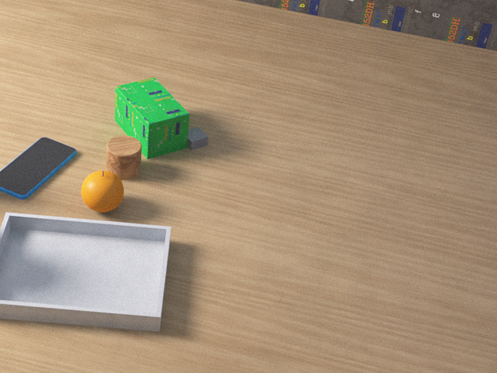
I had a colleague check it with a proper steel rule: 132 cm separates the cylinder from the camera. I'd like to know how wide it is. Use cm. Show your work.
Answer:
Depth ~ 132.0 cm (given)
Opposite edges: (106, 157), (141, 158)
Size in pixels = sqrt((141 - 106)**2 + (158 - 157)**2) = 35 px
Focal length ~ 870 px
Real size = depth * size in pixels / focal length = 132.0 * 35 / 870 = 5.3 cm
